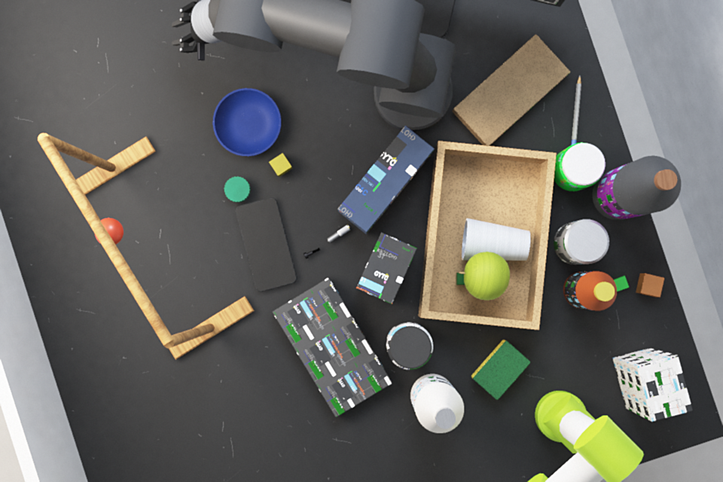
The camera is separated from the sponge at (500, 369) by 1.85 metres.
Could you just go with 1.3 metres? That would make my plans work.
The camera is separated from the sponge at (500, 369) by 1.85 metres.
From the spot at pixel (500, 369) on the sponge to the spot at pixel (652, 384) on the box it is 0.26 metres.
